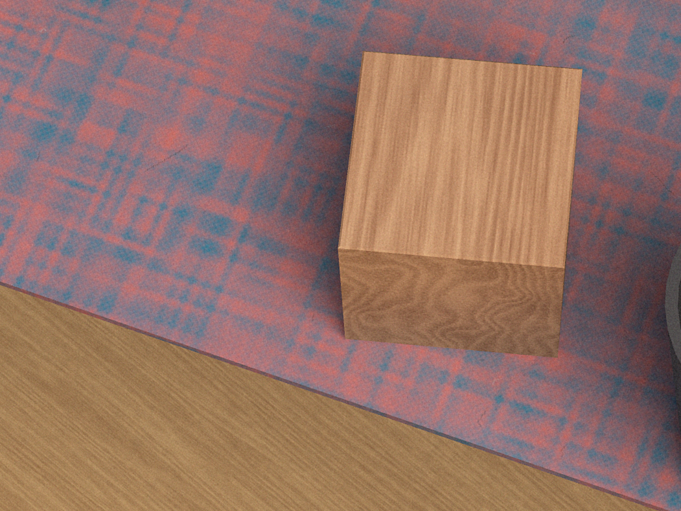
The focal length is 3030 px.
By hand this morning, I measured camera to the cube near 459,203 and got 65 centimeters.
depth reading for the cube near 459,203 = 65 centimeters.
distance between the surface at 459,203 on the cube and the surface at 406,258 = 1.7 centimeters.
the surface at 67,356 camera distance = 136.5 centimeters.
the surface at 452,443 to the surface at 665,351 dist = 65.8 centimeters.
